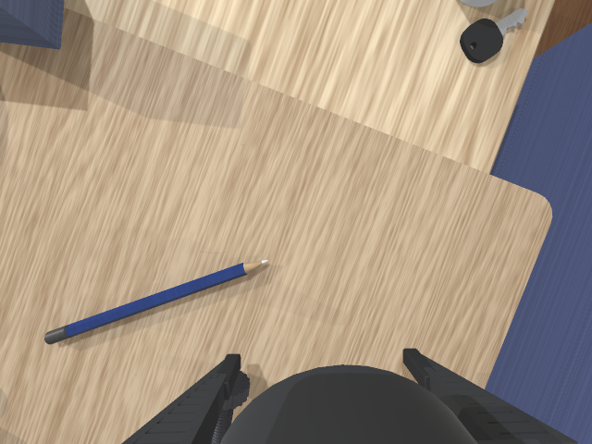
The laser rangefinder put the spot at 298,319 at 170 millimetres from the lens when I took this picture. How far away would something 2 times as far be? 340 millimetres
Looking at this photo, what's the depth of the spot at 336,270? 169 millimetres
